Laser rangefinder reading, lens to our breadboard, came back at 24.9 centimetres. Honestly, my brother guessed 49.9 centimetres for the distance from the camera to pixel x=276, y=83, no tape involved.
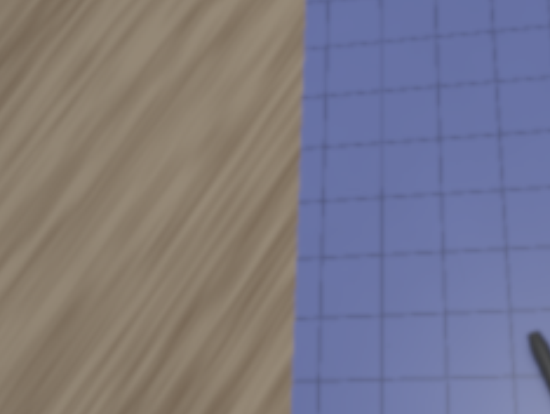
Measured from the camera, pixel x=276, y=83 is 46.4 centimetres away.
